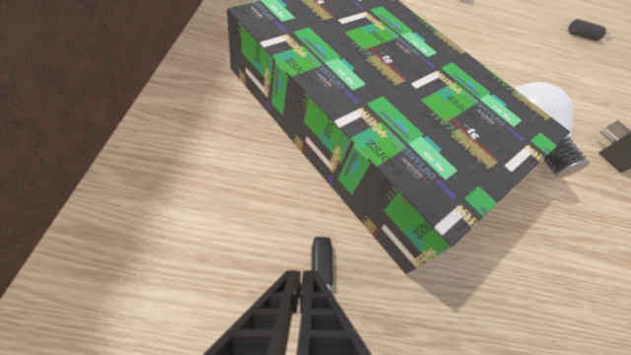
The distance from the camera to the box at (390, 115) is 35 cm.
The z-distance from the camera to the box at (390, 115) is 35 cm.
